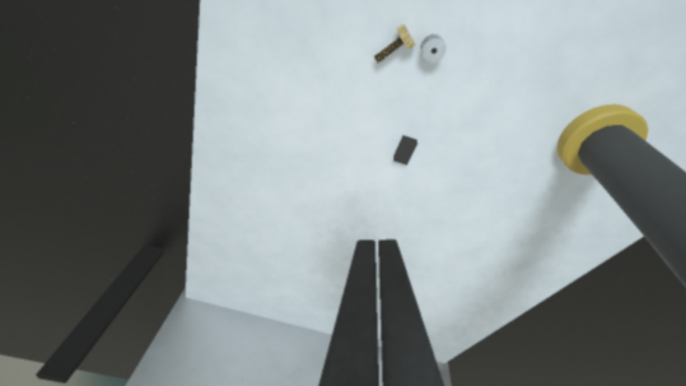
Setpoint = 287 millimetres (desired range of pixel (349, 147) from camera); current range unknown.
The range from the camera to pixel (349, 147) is 398 millimetres.
